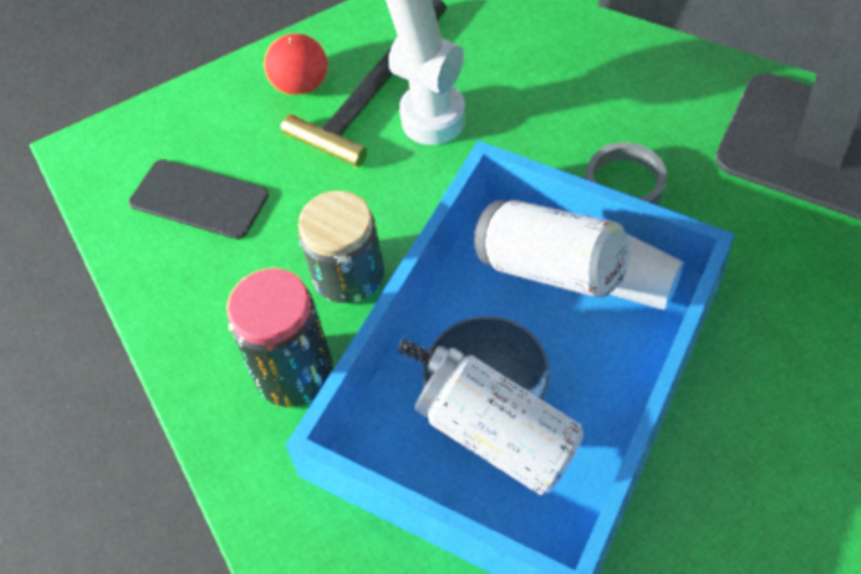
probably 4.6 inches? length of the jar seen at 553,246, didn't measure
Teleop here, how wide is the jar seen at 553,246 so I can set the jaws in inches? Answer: 2.9 inches.
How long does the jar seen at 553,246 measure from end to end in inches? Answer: 6.2 inches.
